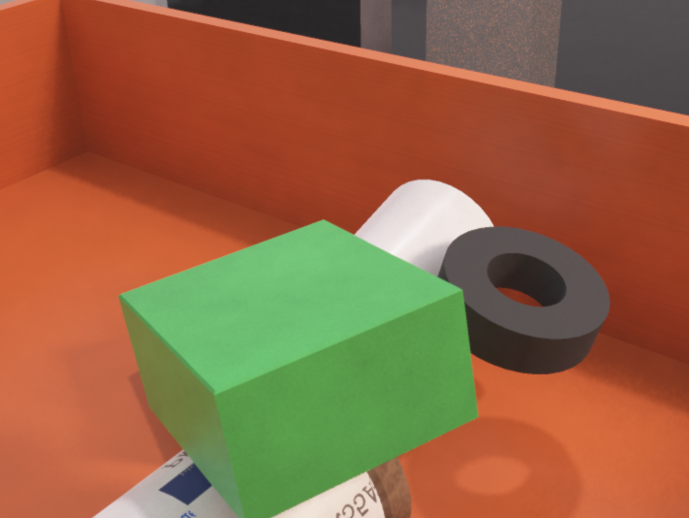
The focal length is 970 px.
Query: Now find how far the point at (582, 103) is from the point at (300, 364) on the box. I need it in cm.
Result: 23.8 cm.
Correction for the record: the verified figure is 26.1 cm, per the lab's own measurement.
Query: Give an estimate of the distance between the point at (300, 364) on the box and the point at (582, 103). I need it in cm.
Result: 26.1 cm.
